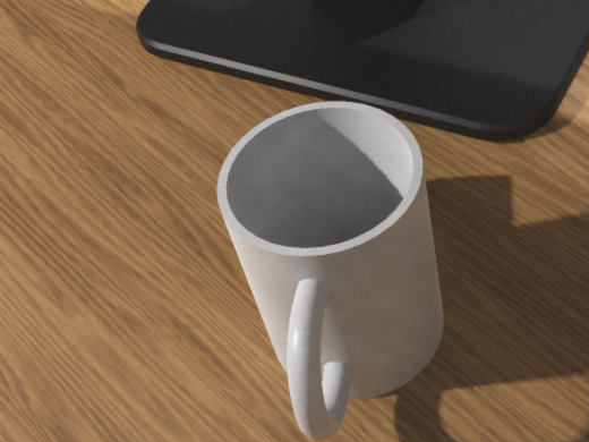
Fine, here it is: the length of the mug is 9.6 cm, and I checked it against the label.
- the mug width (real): 5.6 cm
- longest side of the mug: 9.6 cm
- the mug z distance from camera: 27.7 cm
